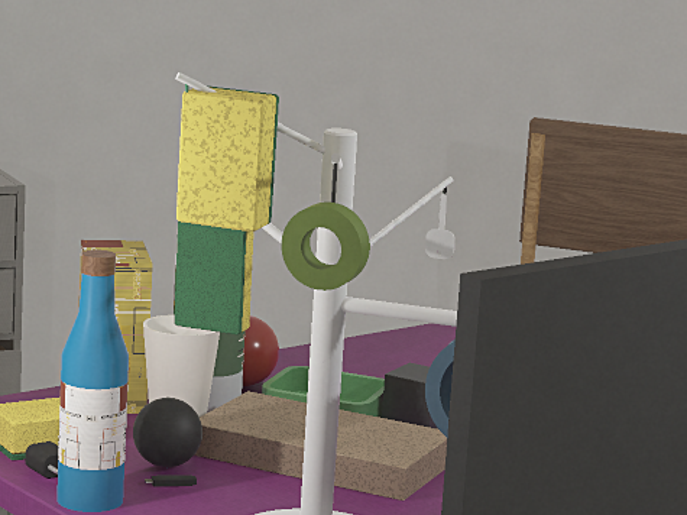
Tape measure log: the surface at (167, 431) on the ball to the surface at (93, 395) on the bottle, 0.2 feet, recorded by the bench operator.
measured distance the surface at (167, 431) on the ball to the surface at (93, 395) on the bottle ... 0.2 feet
